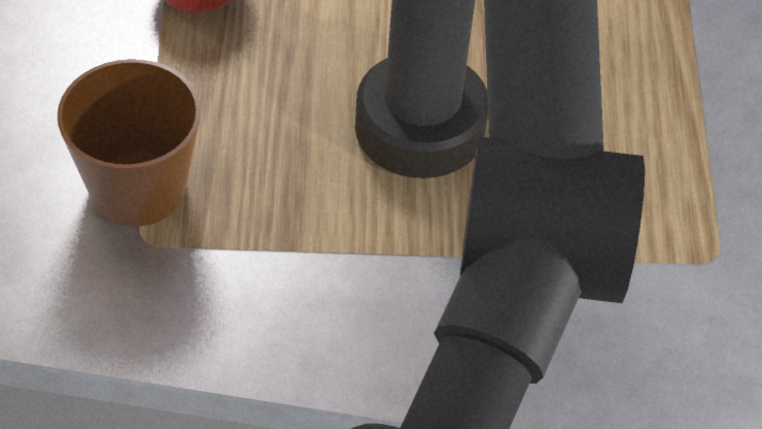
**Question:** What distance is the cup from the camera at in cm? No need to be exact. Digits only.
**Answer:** 109

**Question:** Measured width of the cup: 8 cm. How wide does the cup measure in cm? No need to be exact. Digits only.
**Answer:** 8

